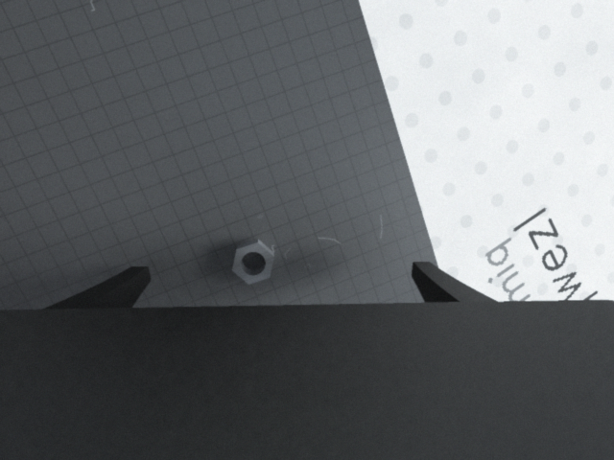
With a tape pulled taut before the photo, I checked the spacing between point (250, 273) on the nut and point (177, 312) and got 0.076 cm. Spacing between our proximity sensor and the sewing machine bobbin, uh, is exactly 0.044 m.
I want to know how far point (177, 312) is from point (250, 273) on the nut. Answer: About 0.076 m, going by the photo. Is 0.076 cm a typo?
